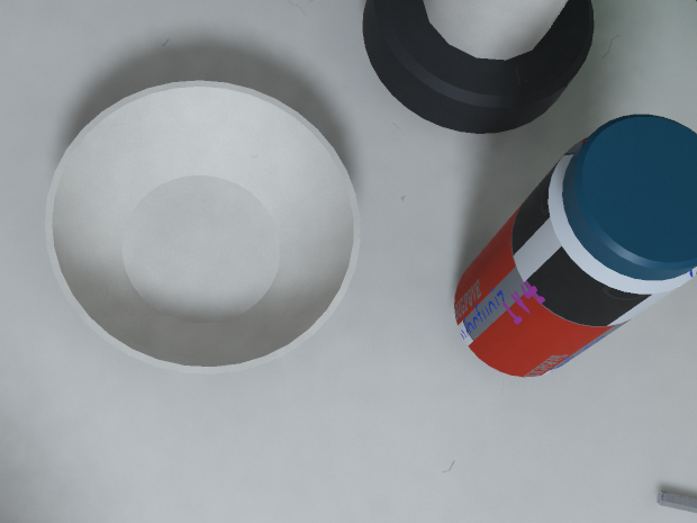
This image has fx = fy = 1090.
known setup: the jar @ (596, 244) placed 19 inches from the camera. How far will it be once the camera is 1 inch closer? 18 inches
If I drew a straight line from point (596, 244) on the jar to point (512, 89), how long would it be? 8 inches
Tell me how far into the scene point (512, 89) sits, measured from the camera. 26 inches
